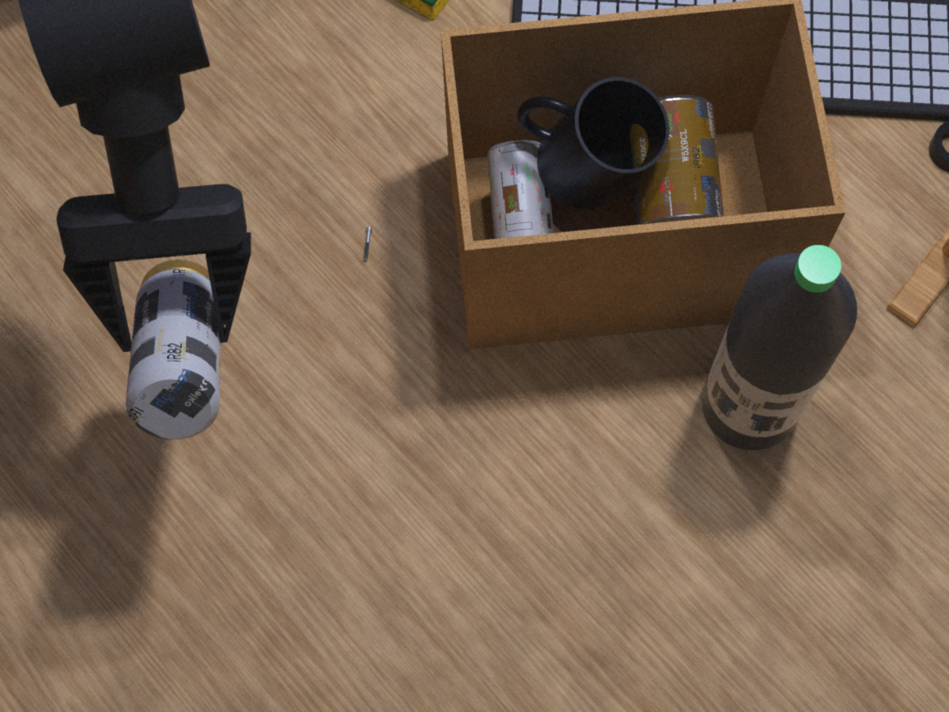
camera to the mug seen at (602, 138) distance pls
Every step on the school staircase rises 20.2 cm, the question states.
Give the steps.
True size: about 8.8 cm
Endpoints: (583, 93), (621, 191)
Size in pixels = sqrt((621 - 583)^2 + (191 - 93)^2) = 105 px
Focal length: about 1520 px
Distance from the camera = focal length * true size / size in pixels = 1520 * 8.8 / 105 = 127.4 cm
